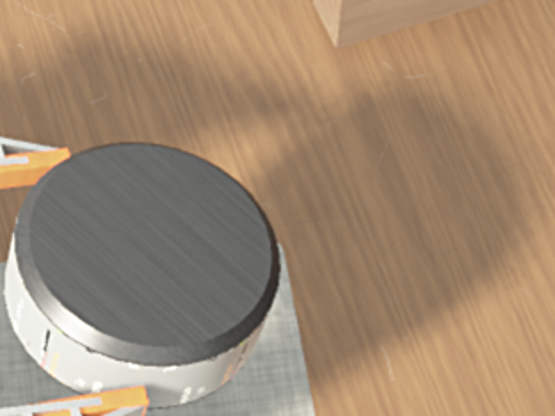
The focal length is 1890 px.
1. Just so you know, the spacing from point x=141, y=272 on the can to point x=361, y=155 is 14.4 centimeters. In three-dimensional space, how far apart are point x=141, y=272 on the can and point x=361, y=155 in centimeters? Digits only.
14.4
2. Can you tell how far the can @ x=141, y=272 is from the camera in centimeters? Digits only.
43.2
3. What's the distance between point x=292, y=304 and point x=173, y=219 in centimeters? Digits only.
9.8
